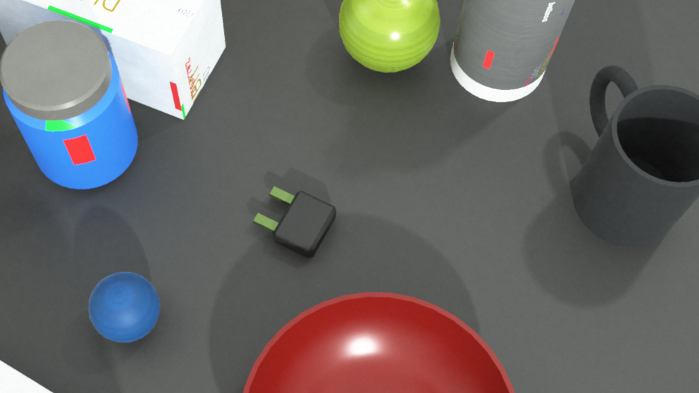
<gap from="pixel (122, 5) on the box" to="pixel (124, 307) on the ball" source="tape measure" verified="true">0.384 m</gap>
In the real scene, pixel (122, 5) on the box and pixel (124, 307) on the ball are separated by 0.384 m, point to point.
